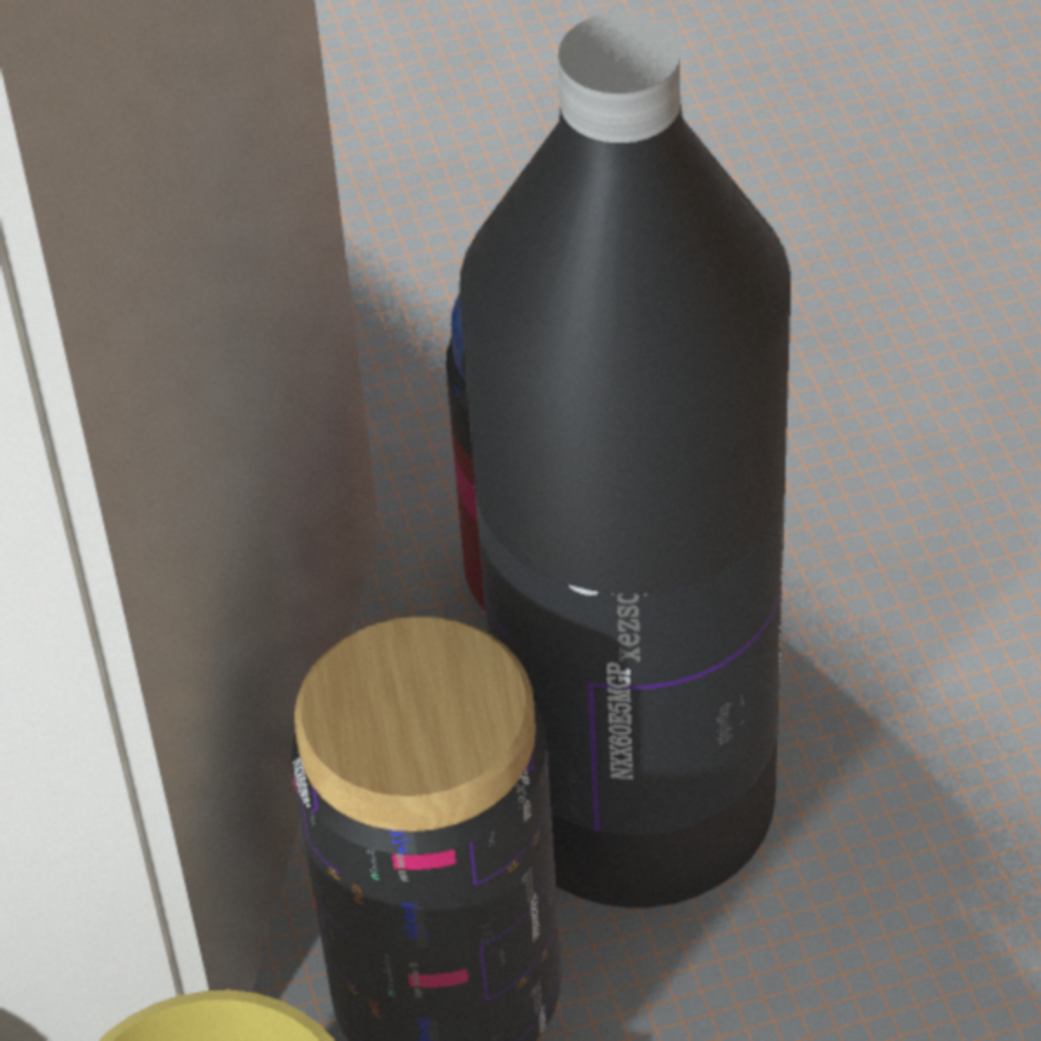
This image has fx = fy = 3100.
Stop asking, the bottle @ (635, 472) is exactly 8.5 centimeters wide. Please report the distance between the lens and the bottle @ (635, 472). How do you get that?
Physical size ≈ 8.5 cm (as stated)
Edge pixels: (474, 459), (785, 459)
Size in pixels = 785 − 474 = 311 px
Depth = focal length × physical size / size in pixels = 3100 × 8.5 / 311 = 84.7 cm
